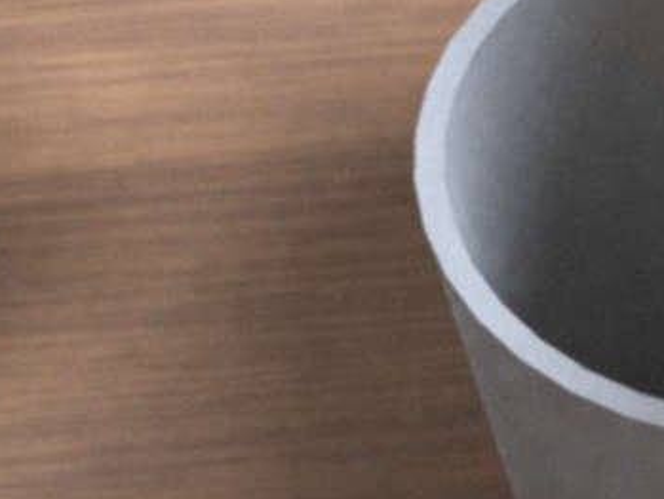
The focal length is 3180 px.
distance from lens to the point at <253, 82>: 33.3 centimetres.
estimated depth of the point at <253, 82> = 33.3 centimetres.
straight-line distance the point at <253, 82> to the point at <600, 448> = 10.5 centimetres.
